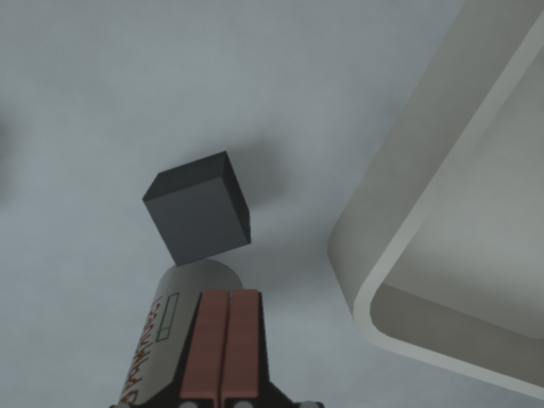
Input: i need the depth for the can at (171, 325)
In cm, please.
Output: 16.5
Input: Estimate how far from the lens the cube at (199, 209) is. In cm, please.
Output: 16.6
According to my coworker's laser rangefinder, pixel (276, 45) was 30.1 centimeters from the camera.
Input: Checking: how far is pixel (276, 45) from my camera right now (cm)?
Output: 30.1
